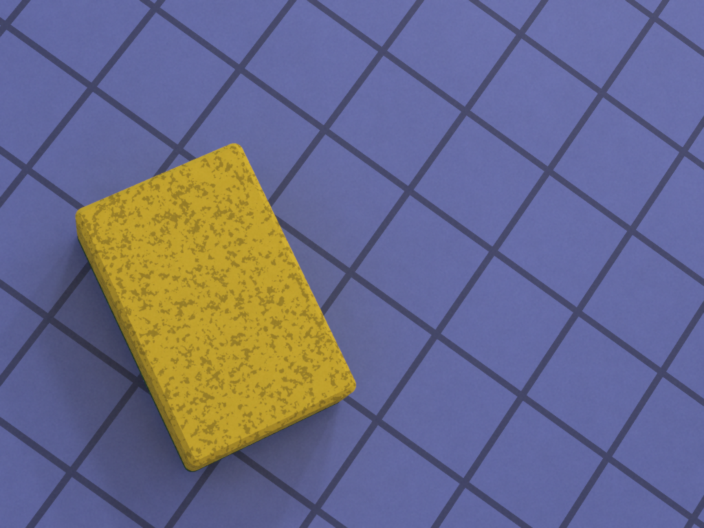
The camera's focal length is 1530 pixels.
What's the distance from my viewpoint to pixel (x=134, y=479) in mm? 569
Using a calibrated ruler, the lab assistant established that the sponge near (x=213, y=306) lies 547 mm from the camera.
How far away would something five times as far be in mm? 2735
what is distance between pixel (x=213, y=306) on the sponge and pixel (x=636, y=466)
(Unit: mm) 180
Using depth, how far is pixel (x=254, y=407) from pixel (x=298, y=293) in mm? 44
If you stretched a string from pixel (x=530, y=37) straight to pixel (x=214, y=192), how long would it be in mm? 157
